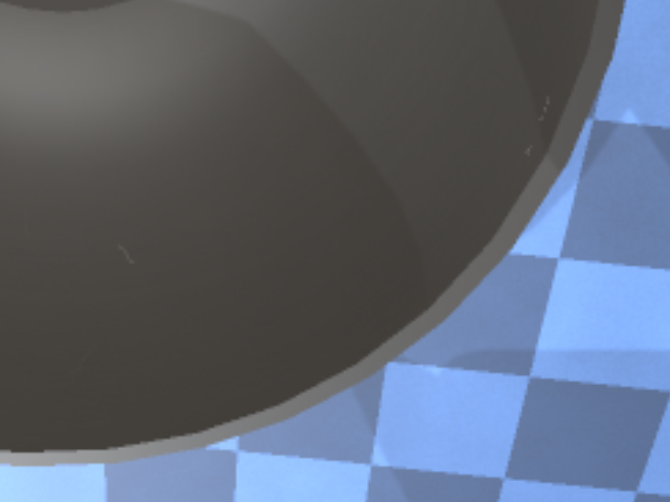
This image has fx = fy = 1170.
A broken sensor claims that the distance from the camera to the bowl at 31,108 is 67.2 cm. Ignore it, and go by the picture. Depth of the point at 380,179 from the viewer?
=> 18.1 cm
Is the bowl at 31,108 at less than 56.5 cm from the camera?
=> Yes
